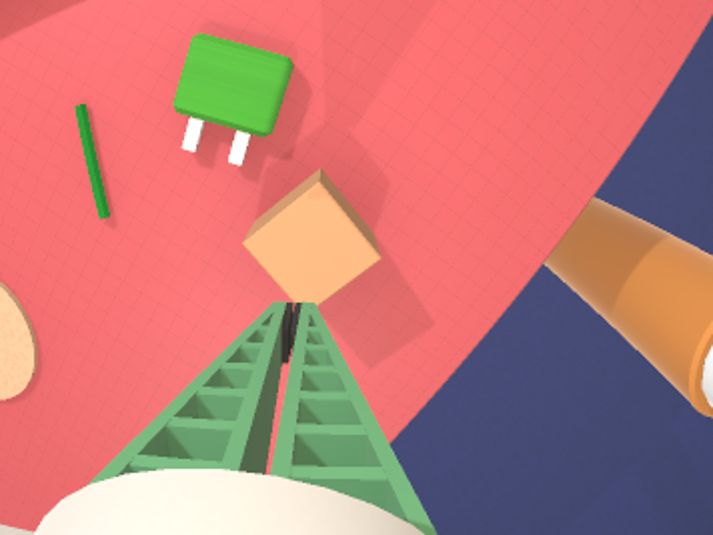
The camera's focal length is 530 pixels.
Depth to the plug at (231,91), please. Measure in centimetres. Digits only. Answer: 21.2
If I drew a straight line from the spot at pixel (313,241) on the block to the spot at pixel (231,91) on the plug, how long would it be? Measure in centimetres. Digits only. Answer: 7.4
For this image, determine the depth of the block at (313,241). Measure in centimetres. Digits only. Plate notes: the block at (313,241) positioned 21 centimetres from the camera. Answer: 21
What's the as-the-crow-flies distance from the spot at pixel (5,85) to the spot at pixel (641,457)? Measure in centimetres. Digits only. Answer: 178.7
